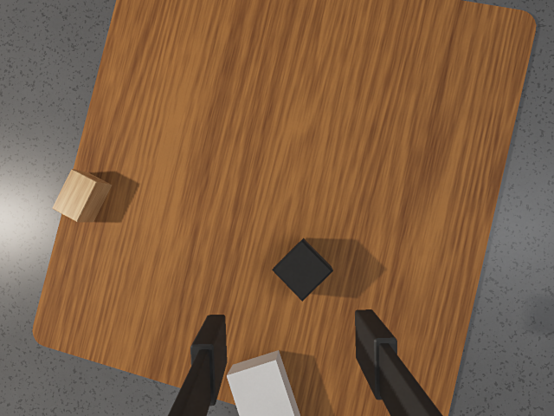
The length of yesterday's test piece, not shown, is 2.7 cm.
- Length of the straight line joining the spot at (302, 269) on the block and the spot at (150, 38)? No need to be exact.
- 21 cm
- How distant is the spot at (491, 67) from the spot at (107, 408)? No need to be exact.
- 37 cm
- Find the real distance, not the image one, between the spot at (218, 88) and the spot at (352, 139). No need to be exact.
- 11 cm
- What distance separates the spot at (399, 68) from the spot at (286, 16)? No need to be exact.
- 9 cm
